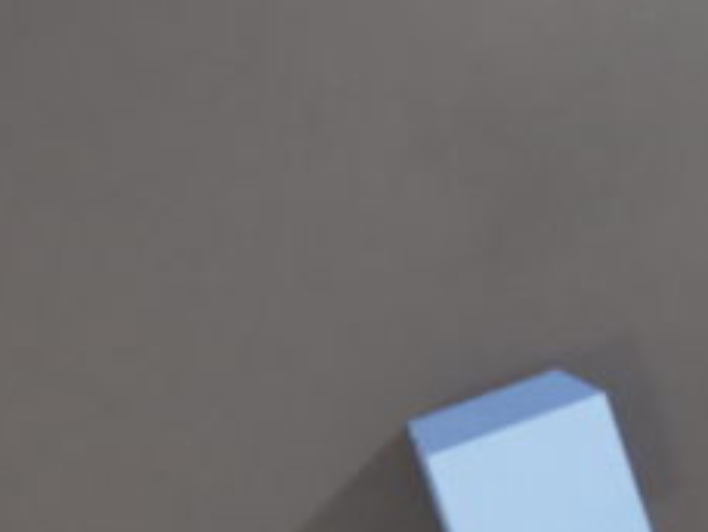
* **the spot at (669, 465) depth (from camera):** 28 cm
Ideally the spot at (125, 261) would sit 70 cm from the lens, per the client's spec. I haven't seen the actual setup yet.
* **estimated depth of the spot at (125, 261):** 27 cm
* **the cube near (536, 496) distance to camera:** 24 cm
